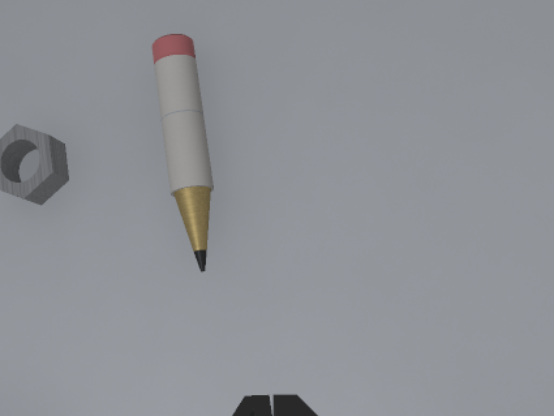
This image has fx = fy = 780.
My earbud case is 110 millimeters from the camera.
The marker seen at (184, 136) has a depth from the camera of 272 millimeters.
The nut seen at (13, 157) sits 295 millimeters from the camera.
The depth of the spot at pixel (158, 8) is 301 millimeters.
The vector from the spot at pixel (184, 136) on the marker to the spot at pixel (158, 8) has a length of 61 millimeters.
